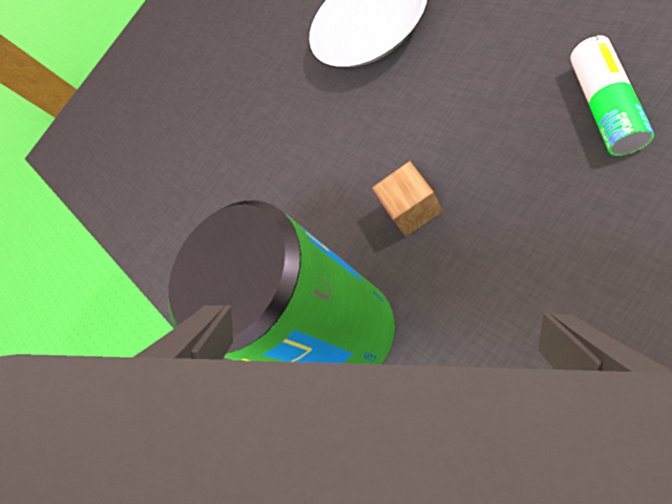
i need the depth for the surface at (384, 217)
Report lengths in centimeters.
29.4 cm

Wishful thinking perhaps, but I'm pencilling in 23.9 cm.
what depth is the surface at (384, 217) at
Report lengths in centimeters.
29.4 cm

